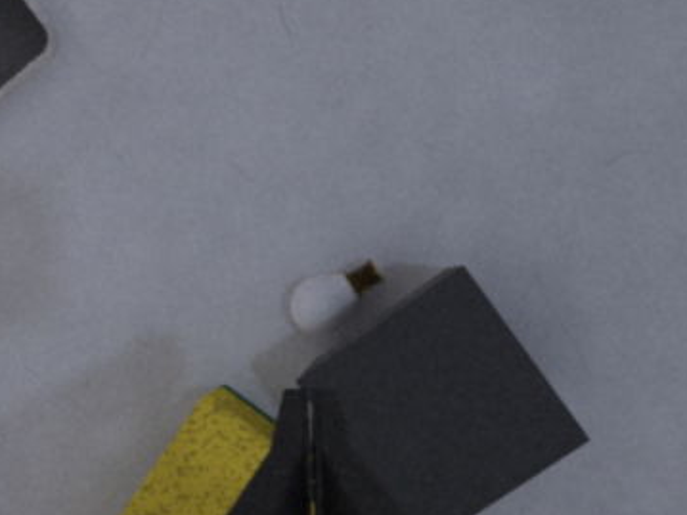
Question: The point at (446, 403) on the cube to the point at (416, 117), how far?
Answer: About 12cm

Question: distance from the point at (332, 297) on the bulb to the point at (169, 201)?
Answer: About 8.2cm

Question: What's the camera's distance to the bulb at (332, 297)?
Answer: About 27.8cm

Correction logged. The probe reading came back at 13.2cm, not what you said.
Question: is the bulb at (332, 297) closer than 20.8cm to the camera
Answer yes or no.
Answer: Yes

